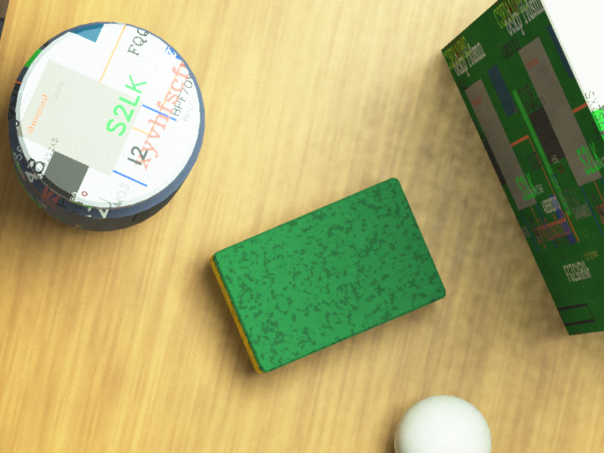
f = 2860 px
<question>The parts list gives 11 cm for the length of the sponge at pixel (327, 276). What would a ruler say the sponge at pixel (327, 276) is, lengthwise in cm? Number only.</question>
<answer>11</answer>
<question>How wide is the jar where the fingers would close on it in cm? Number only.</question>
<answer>10</answer>
